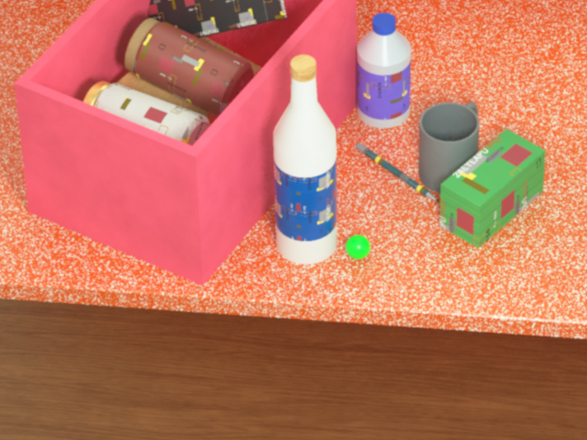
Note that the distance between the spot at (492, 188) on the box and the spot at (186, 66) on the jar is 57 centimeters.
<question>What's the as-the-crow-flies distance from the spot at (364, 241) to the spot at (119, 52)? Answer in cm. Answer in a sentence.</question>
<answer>Measured point to point, the spot at (364, 241) and the spot at (119, 52) are 57 centimeters apart.</answer>
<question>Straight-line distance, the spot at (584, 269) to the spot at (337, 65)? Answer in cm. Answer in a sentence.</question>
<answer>The spot at (584, 269) and the spot at (337, 65) are 58 centimeters apart.</answer>
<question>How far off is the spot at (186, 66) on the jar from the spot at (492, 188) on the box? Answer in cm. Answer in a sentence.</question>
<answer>The distance from the spot at (492, 188) on the box to the spot at (186, 66) on the jar is 57 centimeters.</answer>
